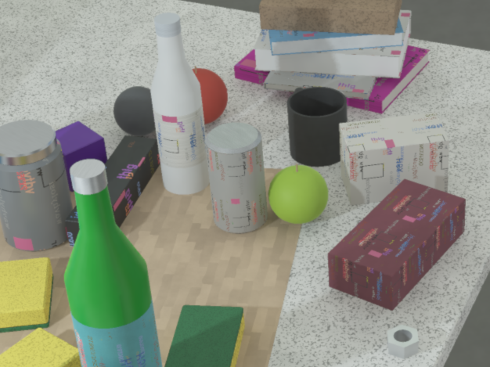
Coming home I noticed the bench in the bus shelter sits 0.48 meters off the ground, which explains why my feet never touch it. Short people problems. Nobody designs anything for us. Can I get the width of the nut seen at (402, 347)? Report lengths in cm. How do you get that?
Depth ~ 132.6 cm
Edge pixels: (387, 341), (418, 341)
Apparent size = 418 - 387 = 31 px
Focal length ~ 1250 px
Real size = depth * apparent size / focal length = 132.6 * 31 / 1250 = 3.3 cm
